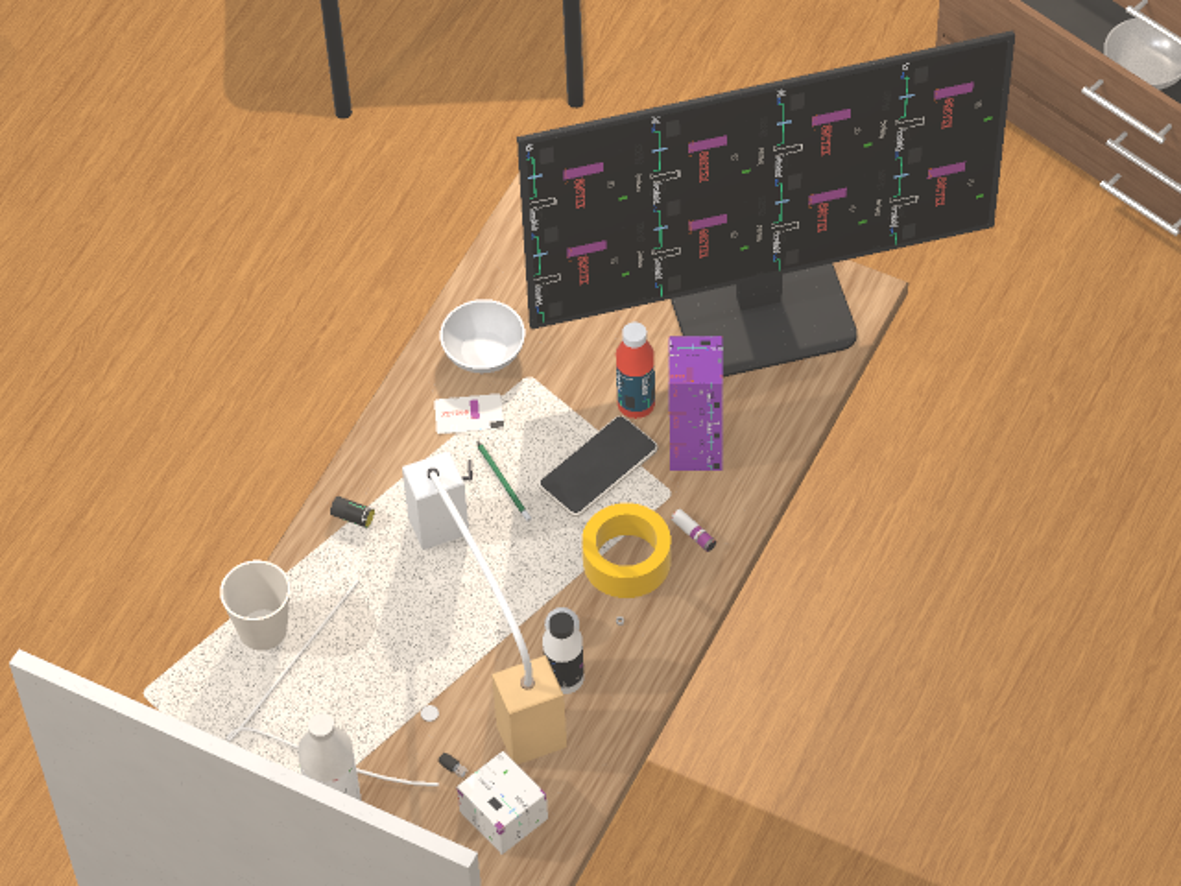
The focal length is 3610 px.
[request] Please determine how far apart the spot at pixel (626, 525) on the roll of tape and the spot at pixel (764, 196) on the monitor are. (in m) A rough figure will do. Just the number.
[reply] 0.4
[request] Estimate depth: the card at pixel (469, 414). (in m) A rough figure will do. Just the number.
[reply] 4.6
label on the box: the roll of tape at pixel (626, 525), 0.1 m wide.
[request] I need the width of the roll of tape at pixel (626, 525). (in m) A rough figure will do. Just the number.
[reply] 0.1
